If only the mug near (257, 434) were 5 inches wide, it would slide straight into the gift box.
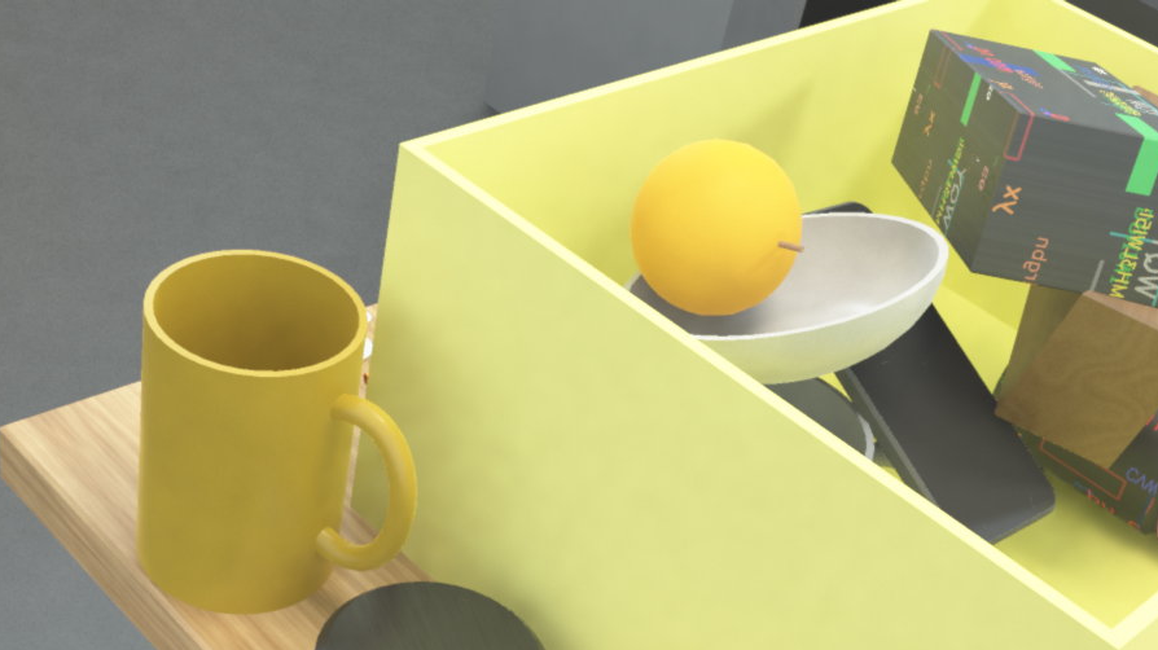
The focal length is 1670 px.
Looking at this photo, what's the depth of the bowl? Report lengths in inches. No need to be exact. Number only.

26

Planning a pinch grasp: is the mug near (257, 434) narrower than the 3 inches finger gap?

no

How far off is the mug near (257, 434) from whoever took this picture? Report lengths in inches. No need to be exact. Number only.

23

